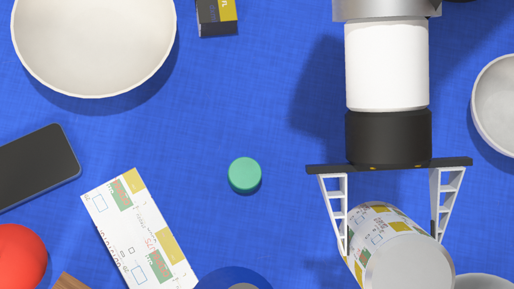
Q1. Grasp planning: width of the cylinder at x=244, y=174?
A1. ~3.6cm

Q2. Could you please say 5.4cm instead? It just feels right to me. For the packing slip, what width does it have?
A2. ~3.6cm

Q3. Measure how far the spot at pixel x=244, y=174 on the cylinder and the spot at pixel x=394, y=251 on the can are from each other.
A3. ~28.8cm

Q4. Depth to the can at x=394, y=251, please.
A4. ~49.5cm

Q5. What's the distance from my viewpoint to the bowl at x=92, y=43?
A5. ~80.2cm

